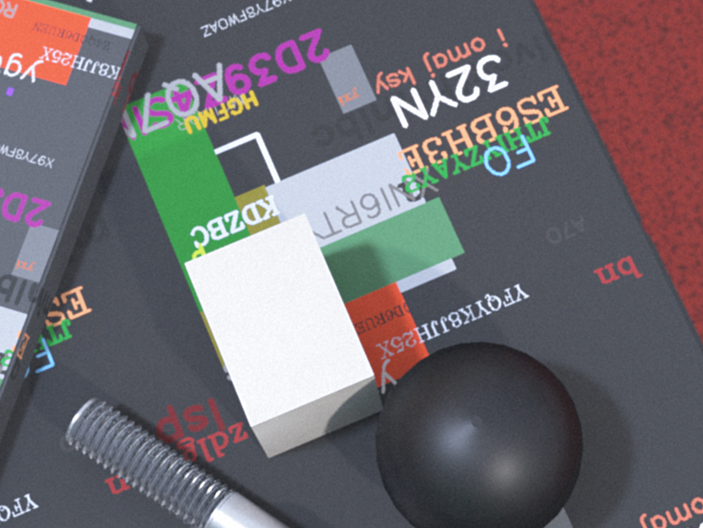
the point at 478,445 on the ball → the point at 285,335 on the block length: 0.065 m
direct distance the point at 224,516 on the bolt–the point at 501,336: 0.097 m
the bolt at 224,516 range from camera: 0.573 m
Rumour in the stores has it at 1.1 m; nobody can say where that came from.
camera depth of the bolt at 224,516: 0.573 m
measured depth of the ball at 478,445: 0.537 m
